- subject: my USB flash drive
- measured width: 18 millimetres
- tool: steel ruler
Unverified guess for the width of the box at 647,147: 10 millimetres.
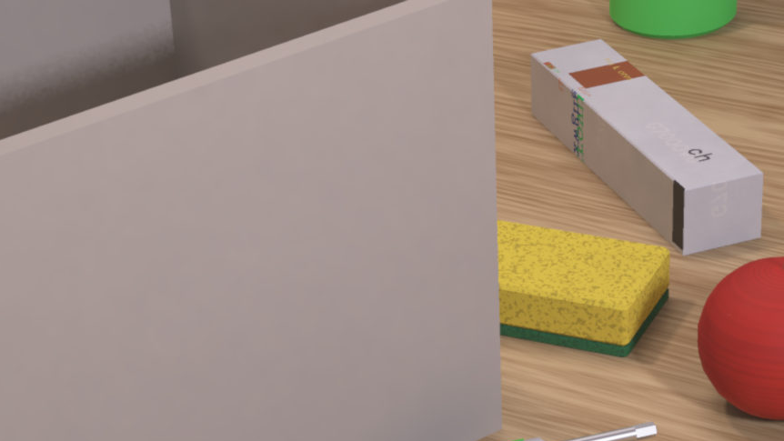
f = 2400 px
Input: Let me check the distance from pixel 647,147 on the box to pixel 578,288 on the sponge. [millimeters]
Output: It's about 138 millimetres.
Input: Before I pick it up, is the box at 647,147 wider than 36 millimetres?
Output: yes
